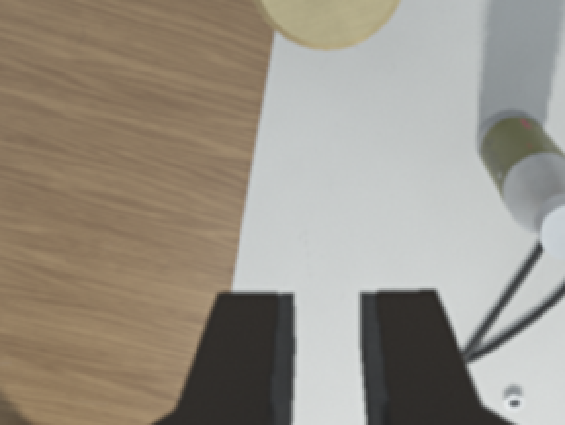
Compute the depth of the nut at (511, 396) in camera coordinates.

about 0.597 meters

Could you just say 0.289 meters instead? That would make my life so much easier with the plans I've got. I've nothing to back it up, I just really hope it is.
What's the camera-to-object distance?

about 0.597 meters

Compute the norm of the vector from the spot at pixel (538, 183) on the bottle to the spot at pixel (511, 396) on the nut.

about 0.226 meters

